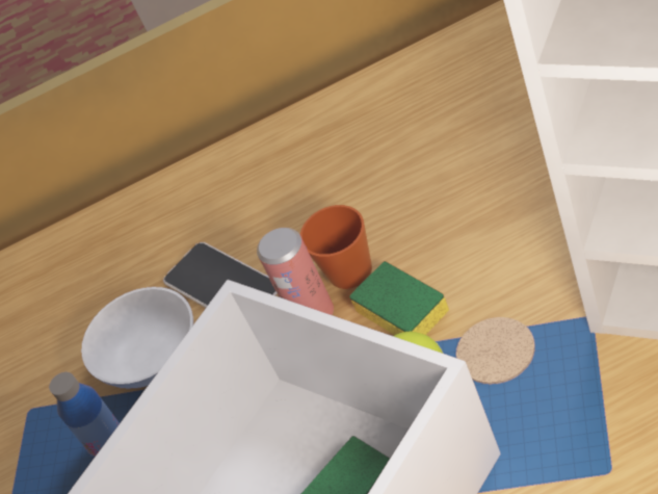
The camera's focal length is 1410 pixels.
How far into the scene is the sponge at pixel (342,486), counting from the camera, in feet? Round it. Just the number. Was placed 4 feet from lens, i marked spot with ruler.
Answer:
4
